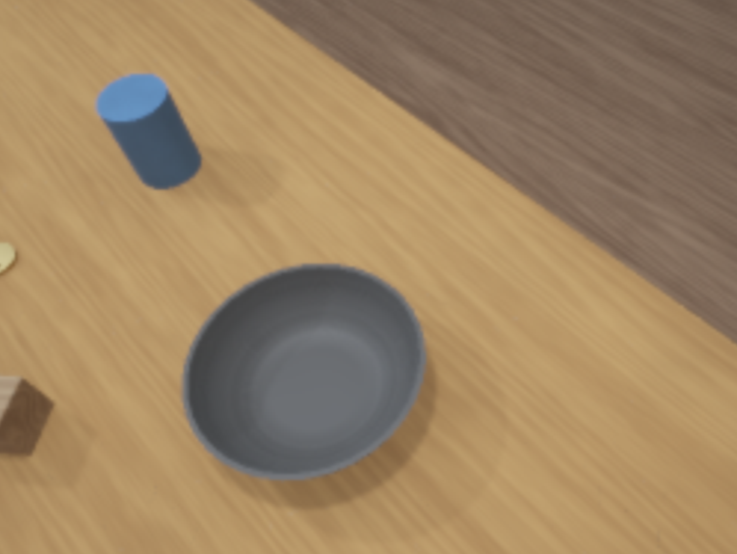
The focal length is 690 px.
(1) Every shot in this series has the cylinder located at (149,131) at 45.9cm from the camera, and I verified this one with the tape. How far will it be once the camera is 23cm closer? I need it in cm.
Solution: 22.9
